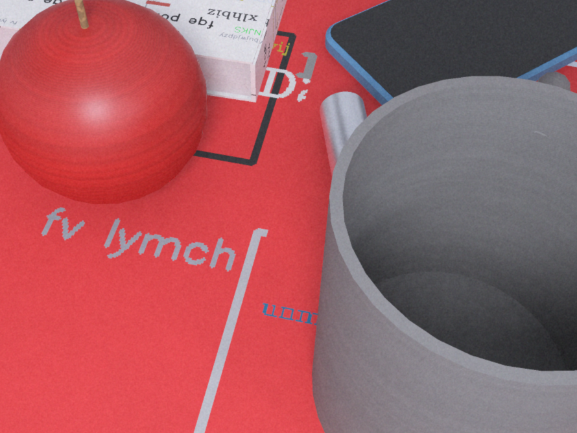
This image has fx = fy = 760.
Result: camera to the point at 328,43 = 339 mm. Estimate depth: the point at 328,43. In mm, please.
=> 339 mm, going by the figure you gave.
